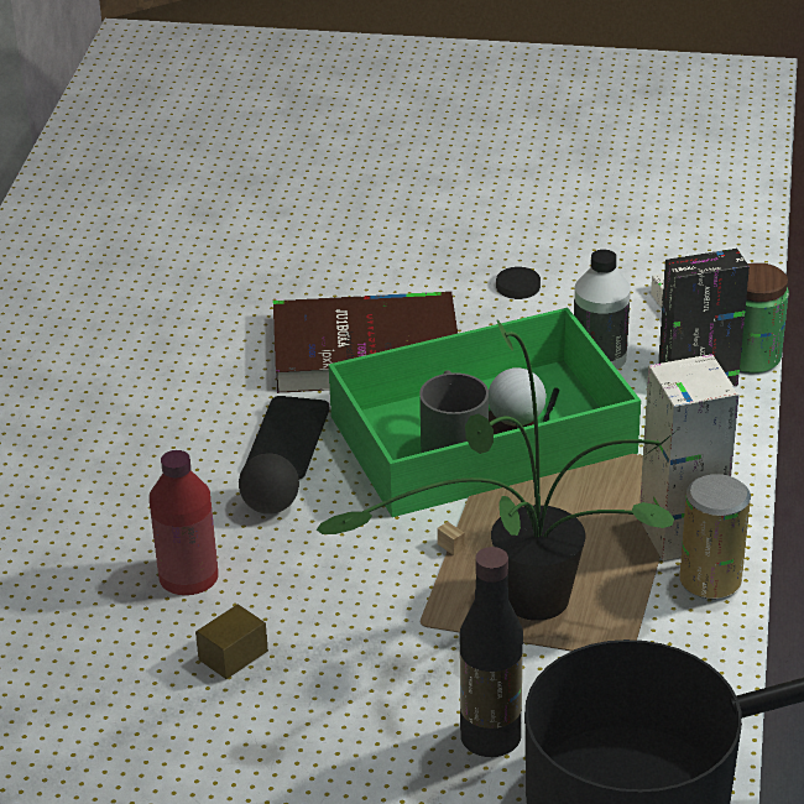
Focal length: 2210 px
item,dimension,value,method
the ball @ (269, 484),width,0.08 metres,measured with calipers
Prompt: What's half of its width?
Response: 0.04 metres

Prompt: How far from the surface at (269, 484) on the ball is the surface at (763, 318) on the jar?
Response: around 0.77 metres

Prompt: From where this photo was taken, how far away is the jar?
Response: around 3.19 metres

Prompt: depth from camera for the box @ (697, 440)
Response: around 2.82 metres

